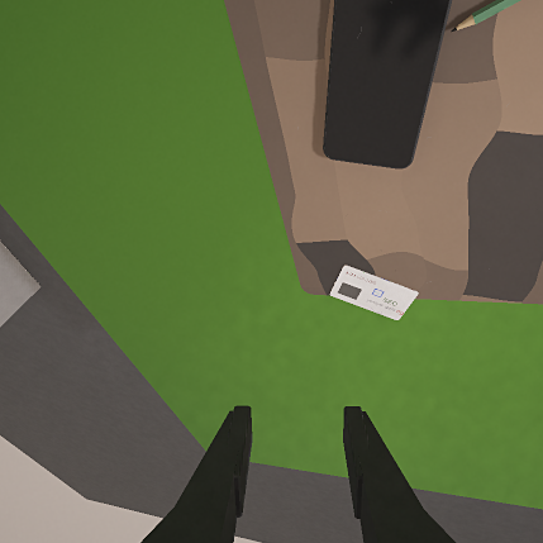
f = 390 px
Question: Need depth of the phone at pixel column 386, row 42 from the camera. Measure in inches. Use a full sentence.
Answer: The camera sees the phone at pixel column 386, row 42 at a depth of 10.4 inches.

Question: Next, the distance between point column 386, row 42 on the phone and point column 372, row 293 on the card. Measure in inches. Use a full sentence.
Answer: Going straight from point column 386, row 42 on the phone to point column 372, row 293 on the card covers 10.3 inches.

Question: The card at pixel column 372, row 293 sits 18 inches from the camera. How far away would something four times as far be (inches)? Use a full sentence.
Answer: That comes to 72 inches.

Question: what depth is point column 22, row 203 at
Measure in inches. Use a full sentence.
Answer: Relative to the camera, point column 22, row 203 sits at a depth of 21 inches.

